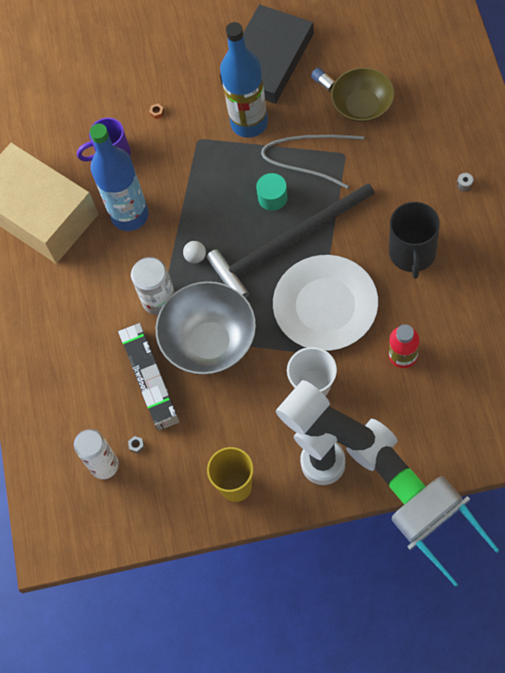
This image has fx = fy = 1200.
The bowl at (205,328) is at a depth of 2.25m.
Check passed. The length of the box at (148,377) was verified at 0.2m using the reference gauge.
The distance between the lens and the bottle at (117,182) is 2.15m.
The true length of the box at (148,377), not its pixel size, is 0.2m.
